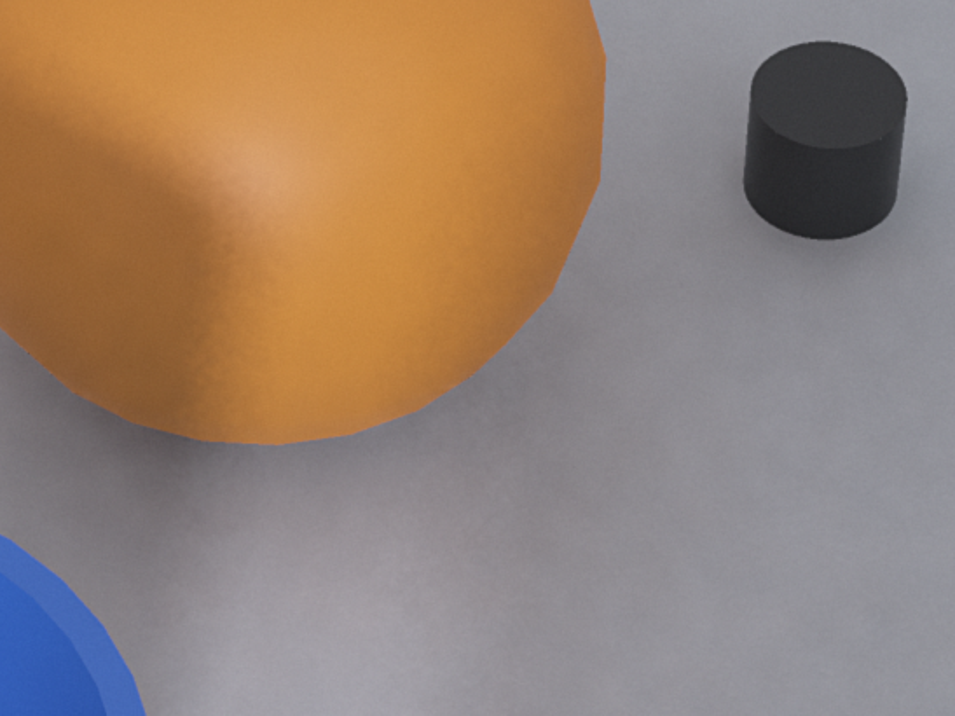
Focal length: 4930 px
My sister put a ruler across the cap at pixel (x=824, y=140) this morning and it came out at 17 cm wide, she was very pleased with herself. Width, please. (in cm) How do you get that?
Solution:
17 cm can't be right, so I'll go by the picture.
Distance ≈ 54.7 cm
Endpoints: (748, 134), (901, 146)
Span in pixels = √((901 - 748)² + (146 - 134)²) = 153 px
Physical span = distance × span in pixels / focal length = 54.7 × 153 / 4930 = 1.7 cm
